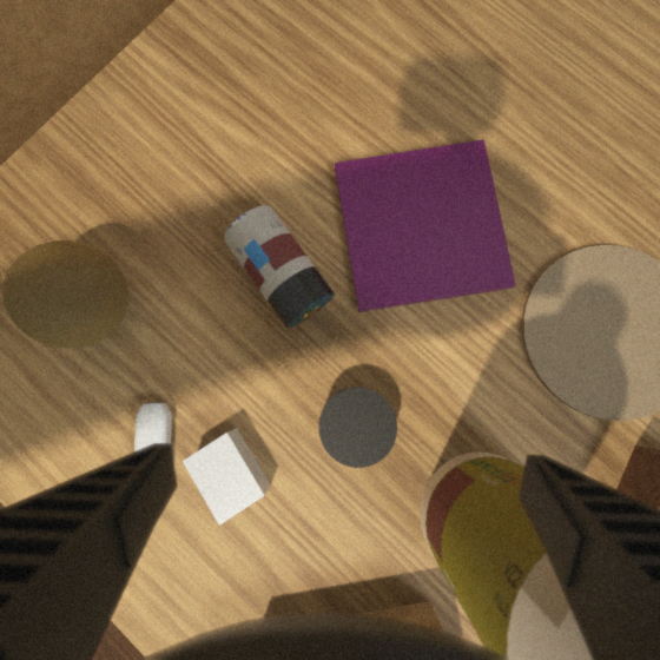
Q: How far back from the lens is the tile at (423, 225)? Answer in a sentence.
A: Along the camera's viewing axis, the tile at (423, 225) is 246 millimetres out.
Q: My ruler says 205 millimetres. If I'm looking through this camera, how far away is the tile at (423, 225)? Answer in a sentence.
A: The tile at (423, 225) has a depth from the camera of 205 millimetres.
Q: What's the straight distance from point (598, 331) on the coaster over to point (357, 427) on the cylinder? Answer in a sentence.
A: The Euclidean distance from point (598, 331) on the coaster to point (357, 427) on the cylinder measures 125 millimetres.
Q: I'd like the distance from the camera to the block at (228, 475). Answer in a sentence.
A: The camera is separated from the block at (228, 475) by 180 millimetres.
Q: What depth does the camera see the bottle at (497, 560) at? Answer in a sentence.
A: Measured from the camera, the bottle at (497, 560) is 110 millimetres away.
